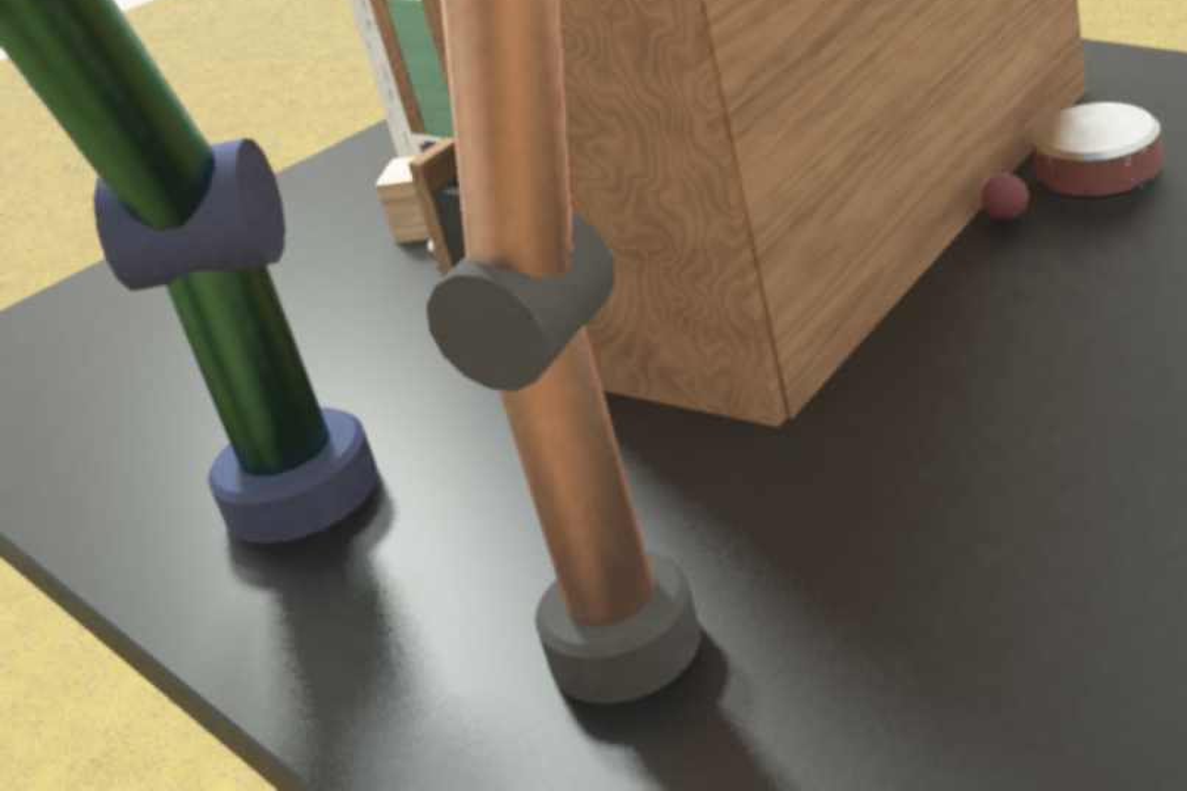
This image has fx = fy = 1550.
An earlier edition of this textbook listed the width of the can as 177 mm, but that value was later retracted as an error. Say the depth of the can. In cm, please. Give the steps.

Real size ≈ 8.3 cm
Edge pixels: (1034, 150), (1161, 150)
Apparent size = 1161 − 1034 = 127 px
Depth = focal length × real size / apparent size = 1550 × 8.3 / 127 = 101.3 cm
